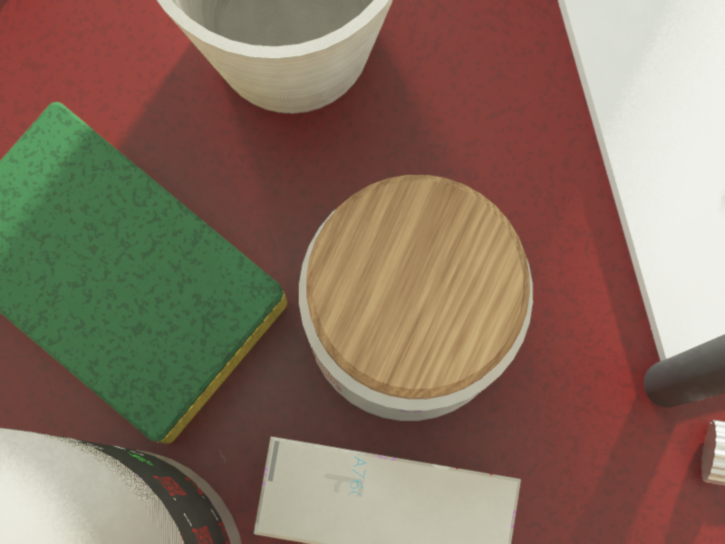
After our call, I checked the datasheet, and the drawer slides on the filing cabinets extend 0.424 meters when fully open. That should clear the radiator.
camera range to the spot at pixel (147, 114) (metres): 0.523
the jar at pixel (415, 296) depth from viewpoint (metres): 0.42
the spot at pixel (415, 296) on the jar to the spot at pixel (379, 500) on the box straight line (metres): 0.054
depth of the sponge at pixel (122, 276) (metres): 0.485
